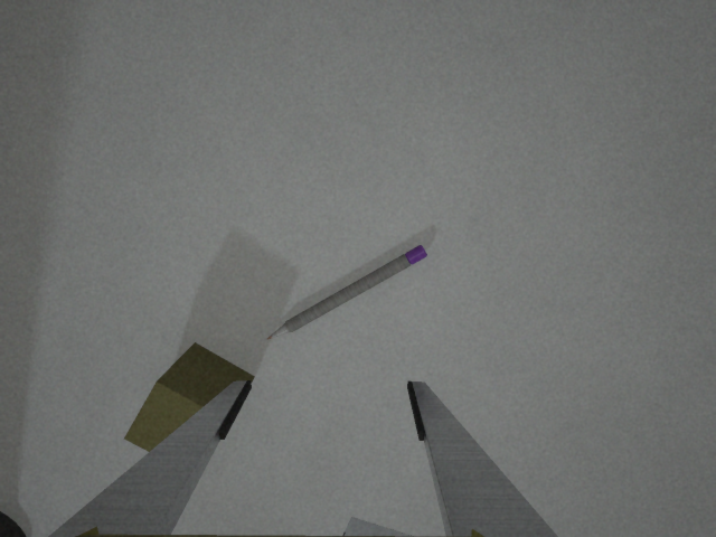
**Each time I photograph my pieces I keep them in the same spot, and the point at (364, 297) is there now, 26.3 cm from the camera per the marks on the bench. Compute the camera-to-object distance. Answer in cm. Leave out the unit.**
26.3

